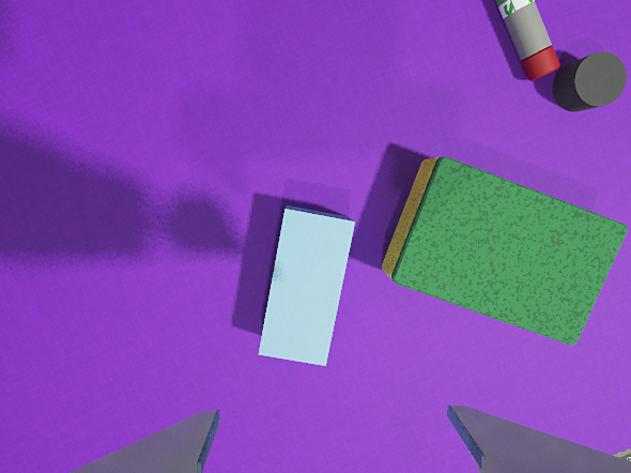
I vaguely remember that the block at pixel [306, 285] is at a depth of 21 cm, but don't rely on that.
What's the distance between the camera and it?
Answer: approximately 23.6 cm
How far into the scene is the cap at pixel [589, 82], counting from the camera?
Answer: approximately 23.5 cm
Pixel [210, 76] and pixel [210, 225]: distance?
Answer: approximately 8.6 cm
